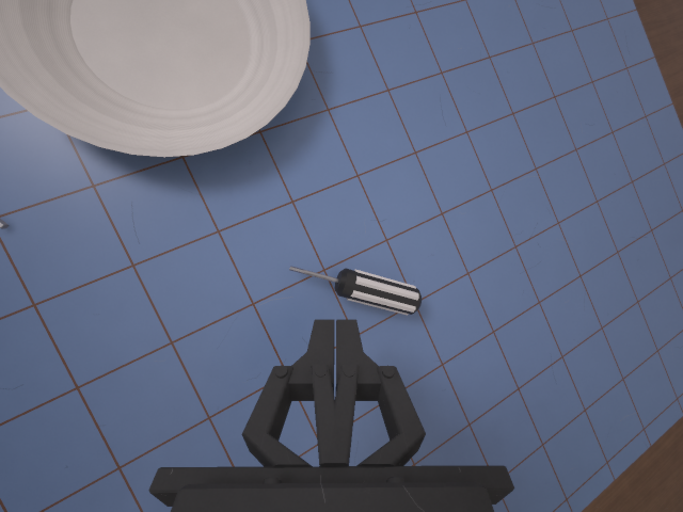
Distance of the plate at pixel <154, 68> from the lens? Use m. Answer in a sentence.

It's roughly 0.18 meters from the lens.

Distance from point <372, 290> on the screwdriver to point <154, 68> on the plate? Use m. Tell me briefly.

Around 0.206 meters, point to point.

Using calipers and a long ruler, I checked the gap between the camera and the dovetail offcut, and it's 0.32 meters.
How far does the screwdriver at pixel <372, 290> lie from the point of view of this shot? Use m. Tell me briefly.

About 0.189 meters.

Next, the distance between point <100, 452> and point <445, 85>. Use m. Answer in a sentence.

I'd say 0.361 meters.

